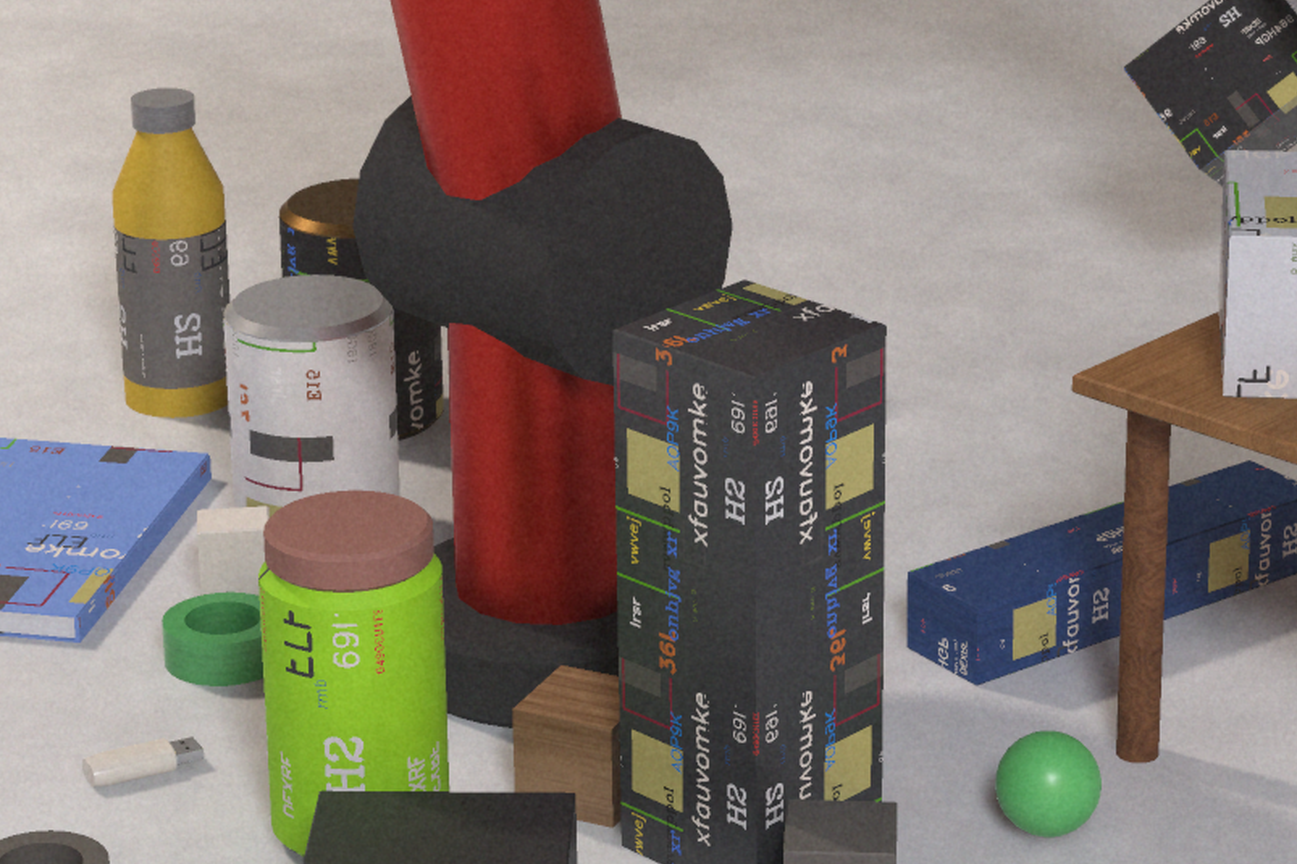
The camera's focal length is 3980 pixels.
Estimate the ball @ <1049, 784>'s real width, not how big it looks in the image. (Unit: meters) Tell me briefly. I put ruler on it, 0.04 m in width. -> 0.04 m wide.
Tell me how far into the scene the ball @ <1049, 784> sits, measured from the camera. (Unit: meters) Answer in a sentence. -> It's 1.52 m away.
